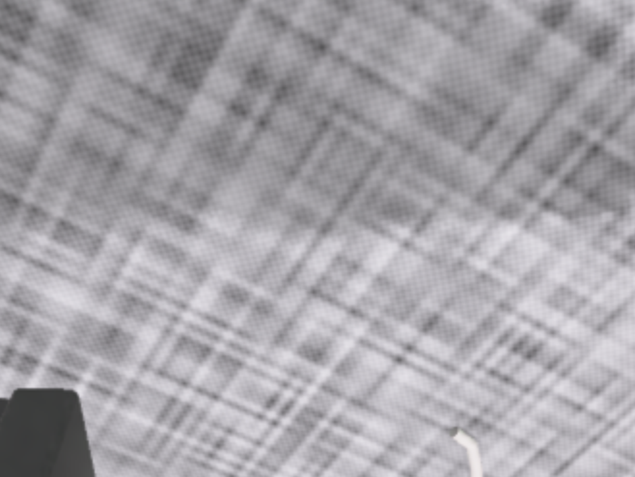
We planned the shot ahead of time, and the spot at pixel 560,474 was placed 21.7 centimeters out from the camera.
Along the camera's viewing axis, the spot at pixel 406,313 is 18.7 centimeters out.
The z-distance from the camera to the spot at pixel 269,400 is 20.3 centimeters.
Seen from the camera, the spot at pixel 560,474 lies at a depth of 21.7 centimeters.
